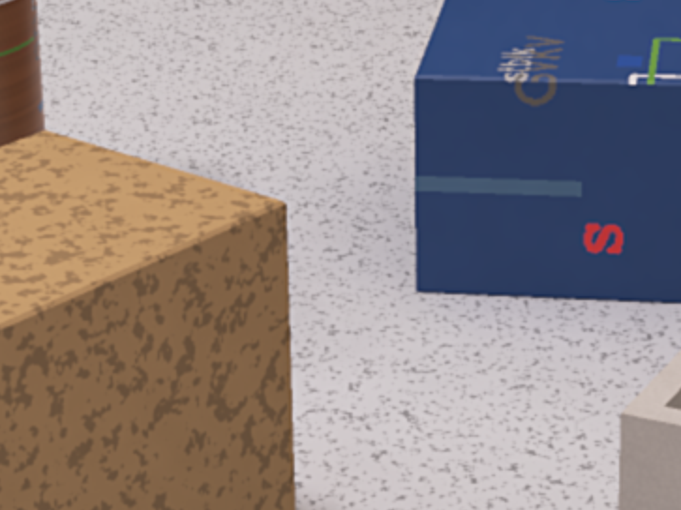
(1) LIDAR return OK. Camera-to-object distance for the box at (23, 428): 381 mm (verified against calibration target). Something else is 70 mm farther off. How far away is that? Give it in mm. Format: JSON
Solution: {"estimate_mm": 451}
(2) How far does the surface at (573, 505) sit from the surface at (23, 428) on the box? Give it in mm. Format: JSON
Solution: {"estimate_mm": 124}
